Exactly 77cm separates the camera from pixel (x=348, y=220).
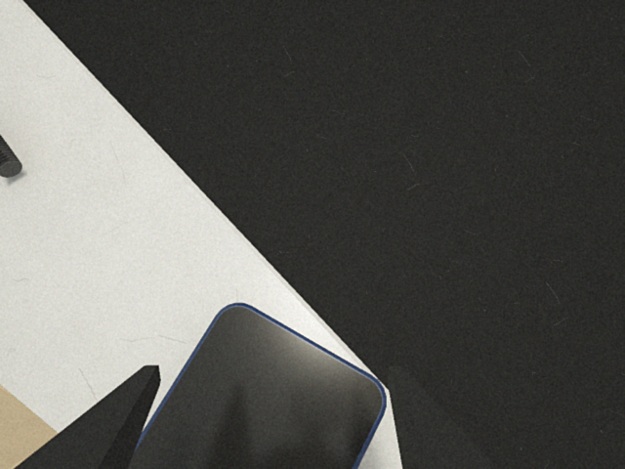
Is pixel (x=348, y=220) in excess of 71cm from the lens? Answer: Yes.
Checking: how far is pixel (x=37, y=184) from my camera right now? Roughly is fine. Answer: Around 19cm.
